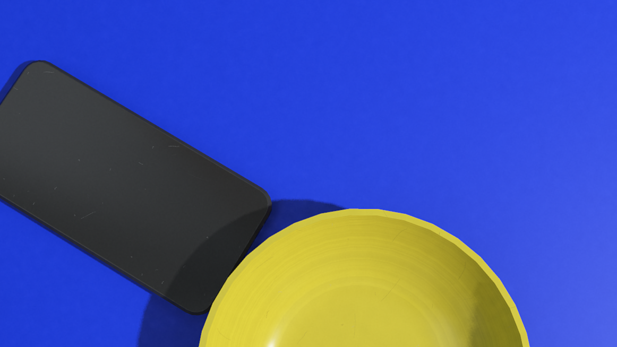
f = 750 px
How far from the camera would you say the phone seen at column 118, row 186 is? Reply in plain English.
The phone seen at column 118, row 186 has a depth from the camera of 0.377 m.
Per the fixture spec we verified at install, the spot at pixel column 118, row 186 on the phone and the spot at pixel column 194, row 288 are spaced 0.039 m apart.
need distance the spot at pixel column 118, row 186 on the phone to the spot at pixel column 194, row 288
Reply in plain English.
Measured point to point, the spot at pixel column 118, row 186 on the phone and the spot at pixel column 194, row 288 are 0.039 m apart.
